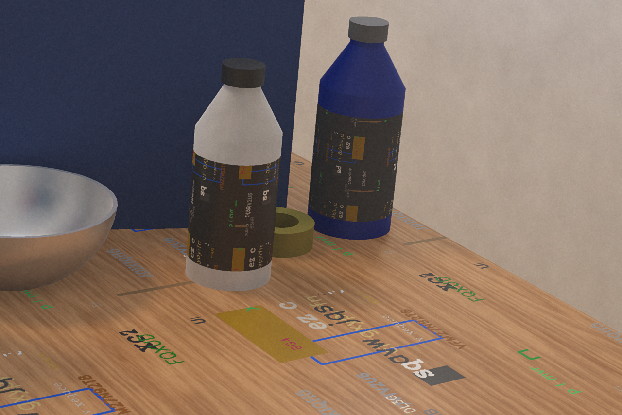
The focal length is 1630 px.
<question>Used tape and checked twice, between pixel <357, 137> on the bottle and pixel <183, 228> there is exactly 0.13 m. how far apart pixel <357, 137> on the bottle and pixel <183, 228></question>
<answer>0.13 m.</answer>
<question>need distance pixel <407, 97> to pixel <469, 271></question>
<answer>0.43 m.</answer>
